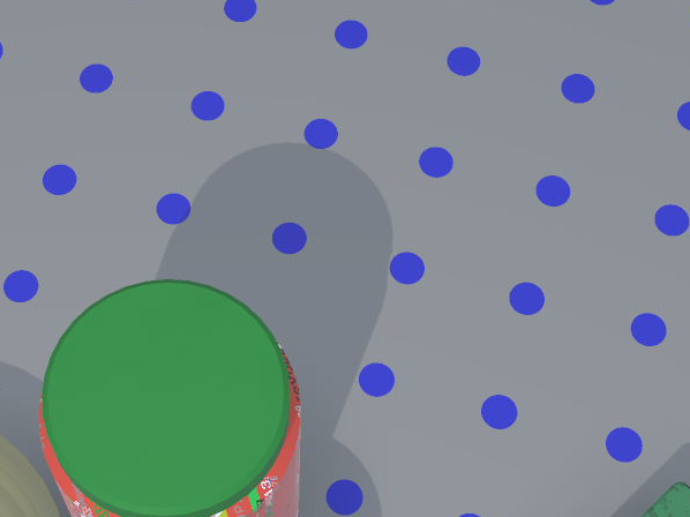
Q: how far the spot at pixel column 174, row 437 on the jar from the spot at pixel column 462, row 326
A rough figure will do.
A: ~8 inches
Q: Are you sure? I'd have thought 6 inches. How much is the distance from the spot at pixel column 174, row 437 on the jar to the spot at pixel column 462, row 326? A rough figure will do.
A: ~8 inches
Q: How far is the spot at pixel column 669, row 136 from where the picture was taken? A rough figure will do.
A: ~29 inches
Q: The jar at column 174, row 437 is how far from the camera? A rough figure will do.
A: ~21 inches
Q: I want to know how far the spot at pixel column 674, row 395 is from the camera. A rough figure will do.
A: ~27 inches
